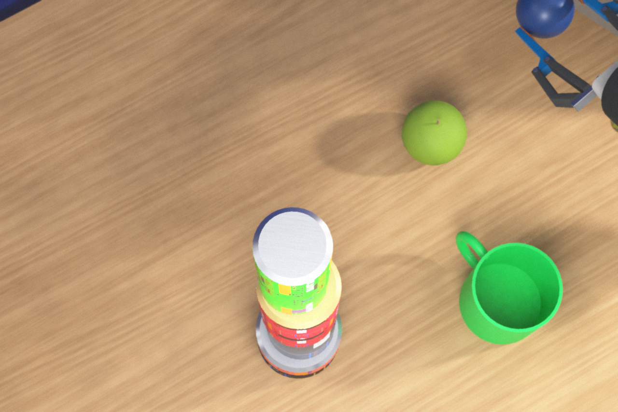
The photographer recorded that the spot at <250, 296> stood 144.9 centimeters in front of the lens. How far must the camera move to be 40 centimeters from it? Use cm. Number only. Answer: 104.9
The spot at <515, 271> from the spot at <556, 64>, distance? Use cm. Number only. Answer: 29.8
